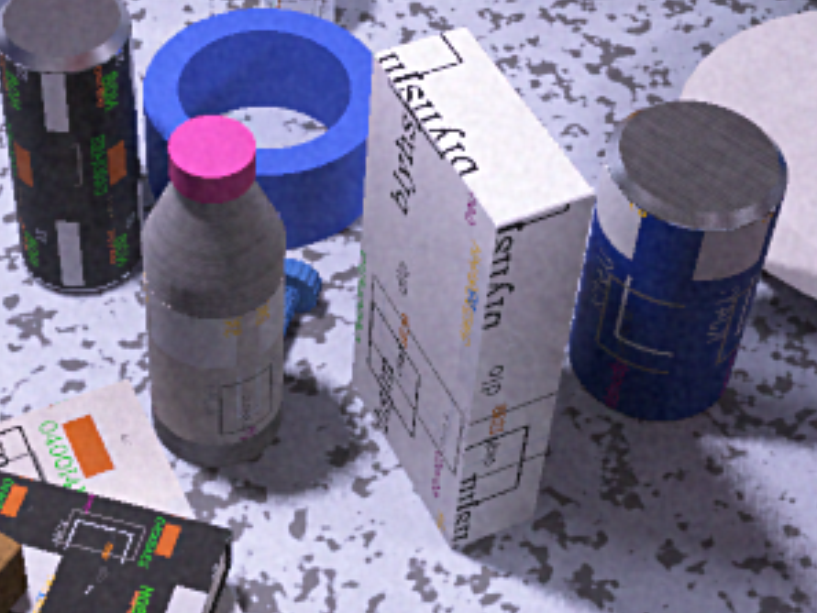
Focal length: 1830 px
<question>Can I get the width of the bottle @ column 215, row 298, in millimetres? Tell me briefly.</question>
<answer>50 millimetres</answer>
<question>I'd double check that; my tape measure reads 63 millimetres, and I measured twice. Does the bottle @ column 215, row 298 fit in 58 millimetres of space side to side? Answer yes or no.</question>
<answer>no</answer>
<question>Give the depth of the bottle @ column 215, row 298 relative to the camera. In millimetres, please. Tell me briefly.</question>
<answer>The depth is 803 millimetres.</answer>
